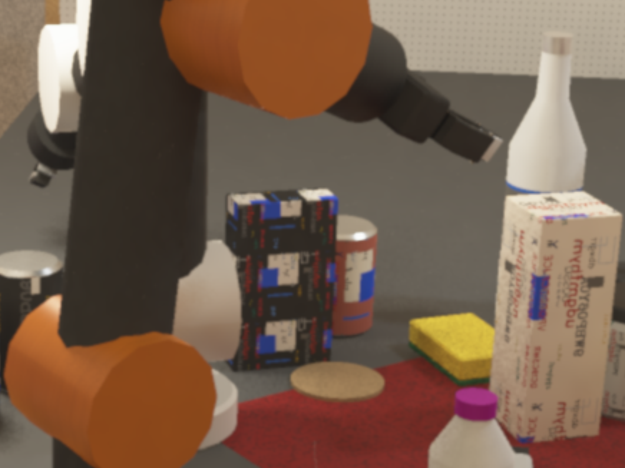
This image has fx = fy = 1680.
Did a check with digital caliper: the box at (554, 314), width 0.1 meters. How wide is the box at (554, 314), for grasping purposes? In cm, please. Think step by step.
Real span = 10.0 cm (your figure)
Answer: 10.0 cm
